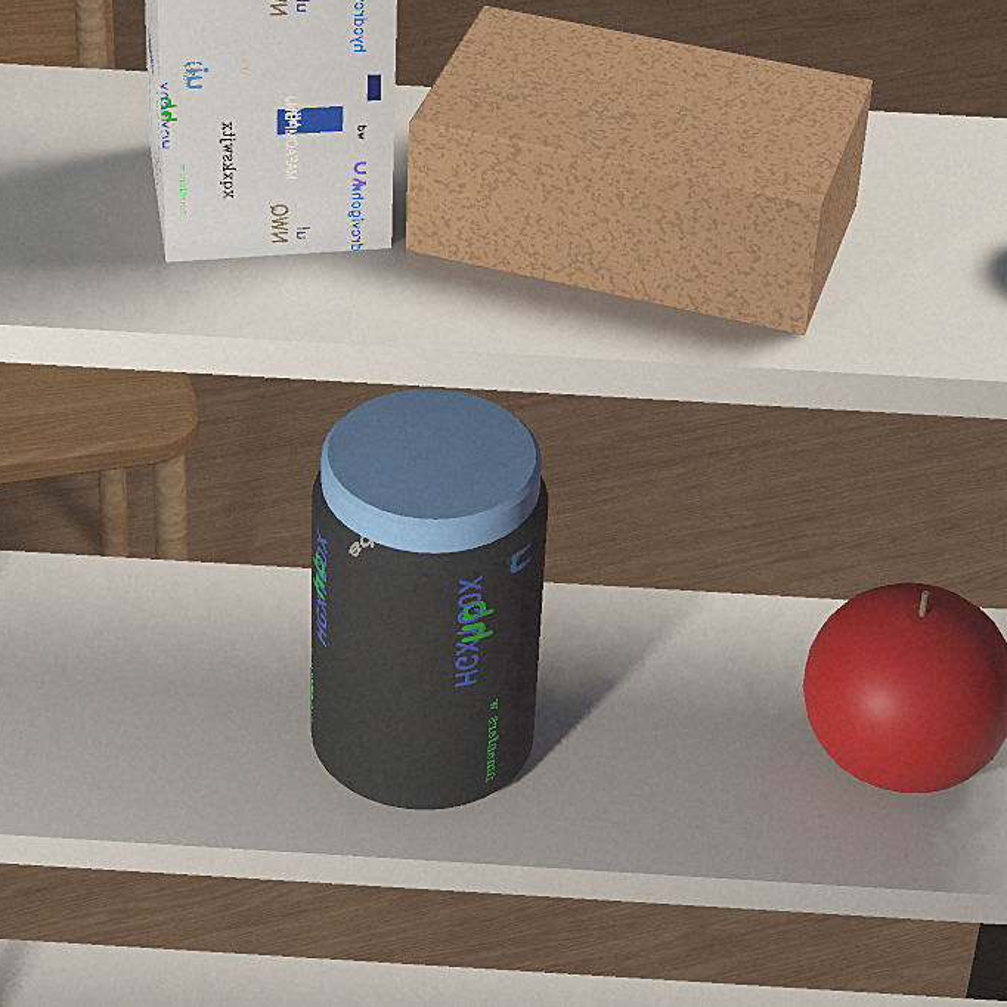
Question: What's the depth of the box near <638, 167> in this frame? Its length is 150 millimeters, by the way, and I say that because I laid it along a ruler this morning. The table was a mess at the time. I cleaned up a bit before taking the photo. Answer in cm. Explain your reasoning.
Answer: True span = 15.0 cm (given)
Edge pixels: (409, 121), (854, 210)
Span in the image = √((854 − 409)² + (210 − 121)²) = 454 px
Focal length ≈ 3040 px
Depth = focal length × true span / span in the image = 3040 × 15.0 / 454 = 100.4 cm
